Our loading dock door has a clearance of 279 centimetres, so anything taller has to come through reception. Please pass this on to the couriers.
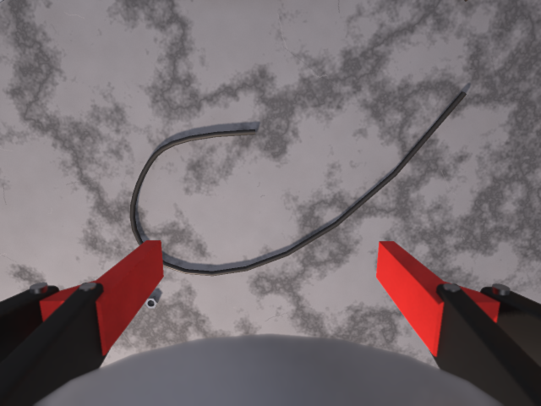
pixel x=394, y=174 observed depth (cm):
27.1
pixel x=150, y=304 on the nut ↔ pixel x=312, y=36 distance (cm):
27.4
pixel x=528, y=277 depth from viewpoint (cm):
29.2
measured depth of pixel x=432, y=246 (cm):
28.8
